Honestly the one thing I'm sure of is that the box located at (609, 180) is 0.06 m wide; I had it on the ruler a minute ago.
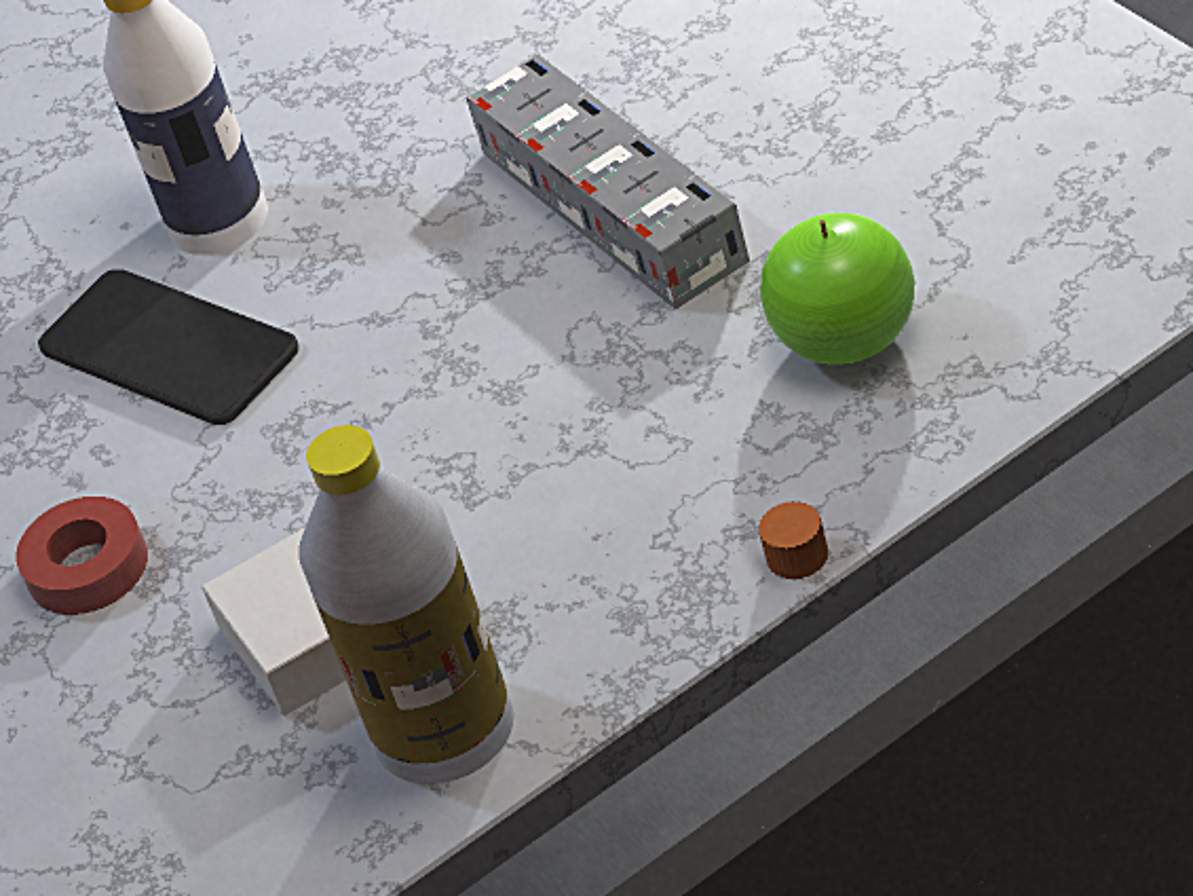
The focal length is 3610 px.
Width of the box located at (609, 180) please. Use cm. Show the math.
Real span = 6.0 cm (from the question)
There's nothing to calculate: the width is 6.0 cm.
